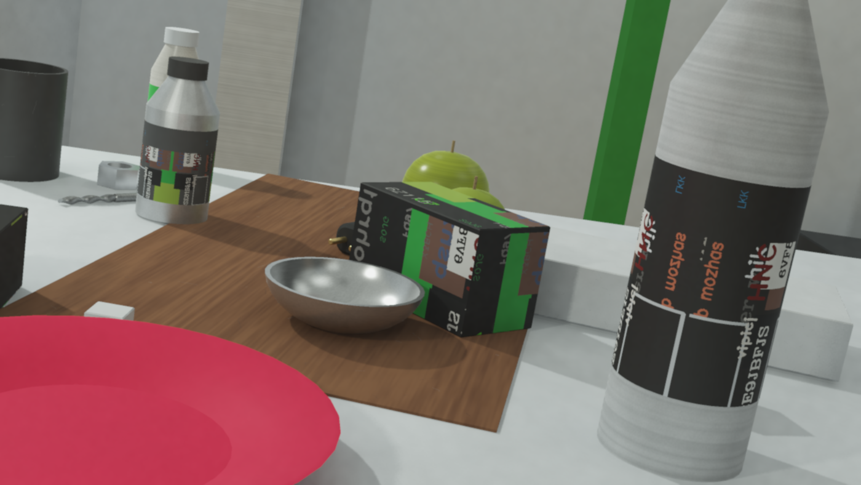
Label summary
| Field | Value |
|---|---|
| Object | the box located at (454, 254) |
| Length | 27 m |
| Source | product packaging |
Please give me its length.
I think there's been a mix-up: it looks like 0.13 m, not 27 m.
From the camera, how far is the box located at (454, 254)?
0.73 m.
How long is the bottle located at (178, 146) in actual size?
0.12 m.
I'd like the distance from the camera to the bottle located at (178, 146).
0.87 m.
